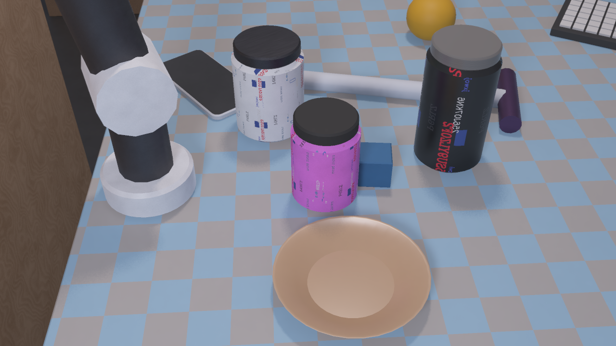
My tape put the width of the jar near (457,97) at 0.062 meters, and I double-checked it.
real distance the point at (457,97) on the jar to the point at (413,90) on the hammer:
0.138 meters.
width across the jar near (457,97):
0.062 meters.
